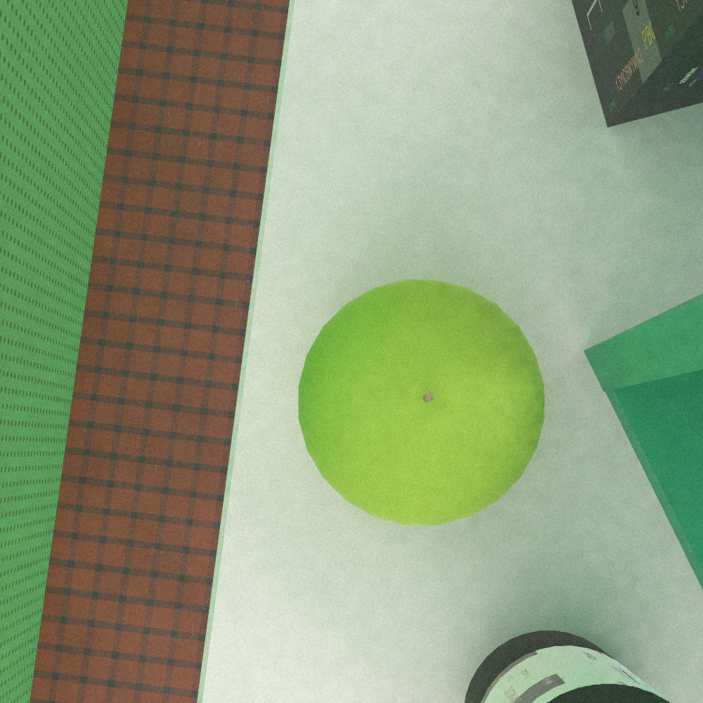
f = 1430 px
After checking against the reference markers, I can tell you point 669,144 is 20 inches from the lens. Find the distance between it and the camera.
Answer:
20 inches
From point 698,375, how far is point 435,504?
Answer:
About 4 inches
